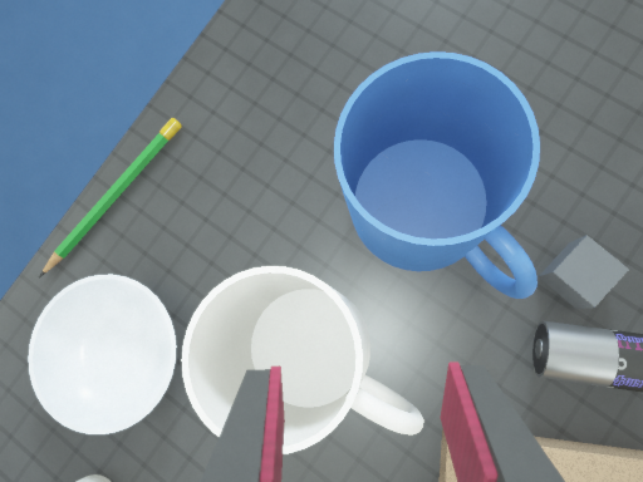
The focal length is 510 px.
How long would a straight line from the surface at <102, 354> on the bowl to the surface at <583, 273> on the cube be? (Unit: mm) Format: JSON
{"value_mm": 310}
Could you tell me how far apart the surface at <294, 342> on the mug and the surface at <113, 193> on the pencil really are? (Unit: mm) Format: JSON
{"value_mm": 165}
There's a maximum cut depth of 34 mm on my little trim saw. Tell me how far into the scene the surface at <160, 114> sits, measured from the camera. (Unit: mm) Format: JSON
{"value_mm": 377}
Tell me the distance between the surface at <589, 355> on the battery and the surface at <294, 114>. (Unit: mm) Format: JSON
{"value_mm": 240}
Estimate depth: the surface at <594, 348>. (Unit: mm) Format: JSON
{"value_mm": 285}
